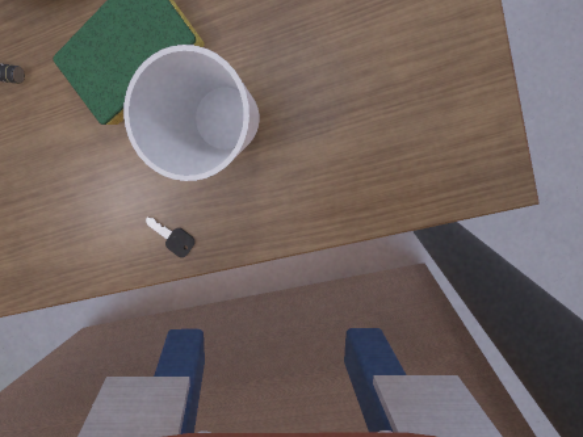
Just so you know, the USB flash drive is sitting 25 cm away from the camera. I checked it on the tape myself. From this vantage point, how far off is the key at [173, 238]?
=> About 33.3 cm.
